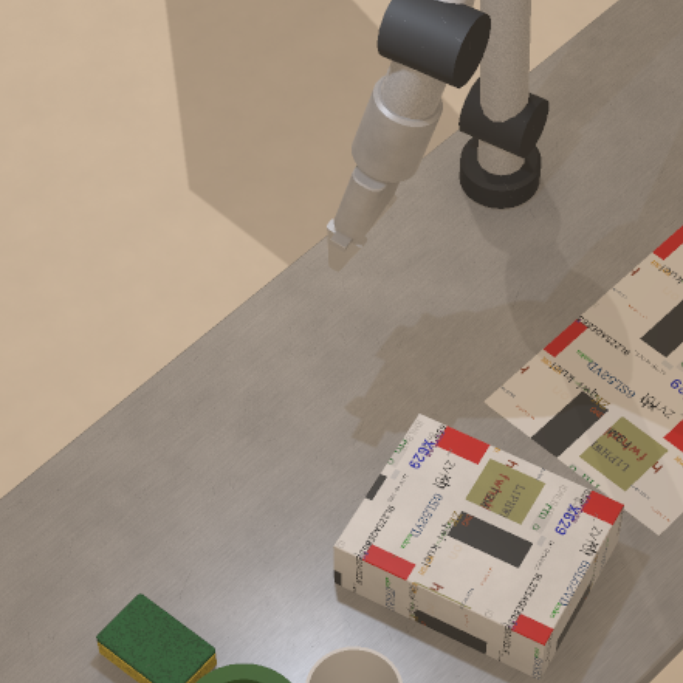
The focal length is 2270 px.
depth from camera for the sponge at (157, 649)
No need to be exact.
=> 6 feet
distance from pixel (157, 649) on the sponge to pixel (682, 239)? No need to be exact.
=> 2 feet
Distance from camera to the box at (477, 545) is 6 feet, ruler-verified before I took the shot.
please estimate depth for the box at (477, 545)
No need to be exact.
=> 6 feet
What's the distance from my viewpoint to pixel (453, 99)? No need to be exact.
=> 10 feet
